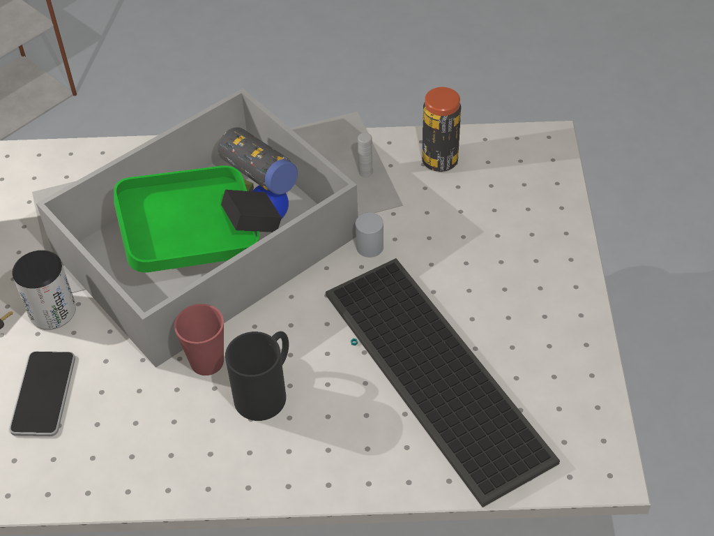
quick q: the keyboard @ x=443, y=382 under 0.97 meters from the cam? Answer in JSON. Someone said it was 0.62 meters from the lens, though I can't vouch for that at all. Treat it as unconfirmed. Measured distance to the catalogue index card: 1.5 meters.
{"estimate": false}
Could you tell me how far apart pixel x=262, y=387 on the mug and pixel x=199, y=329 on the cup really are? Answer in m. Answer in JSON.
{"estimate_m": 0.17}
